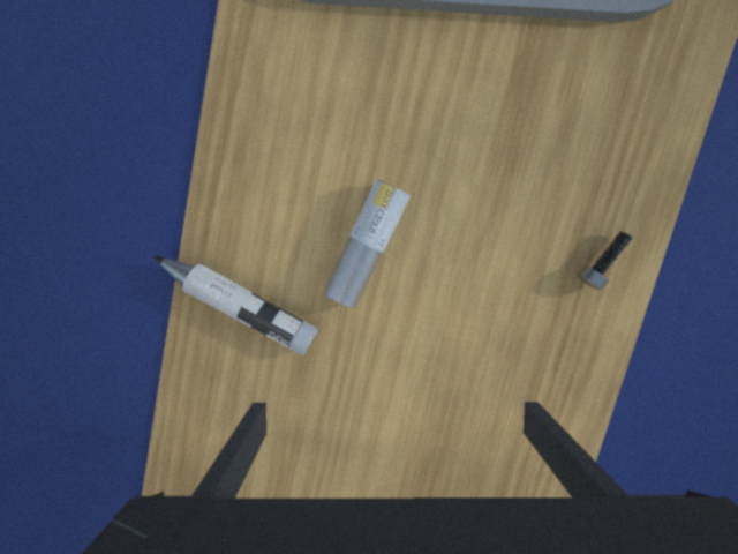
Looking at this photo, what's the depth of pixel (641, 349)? 25.1 cm.
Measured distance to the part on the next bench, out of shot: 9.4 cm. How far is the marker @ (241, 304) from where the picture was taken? 23.5 cm.
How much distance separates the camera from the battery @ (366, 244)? 22.4 cm.
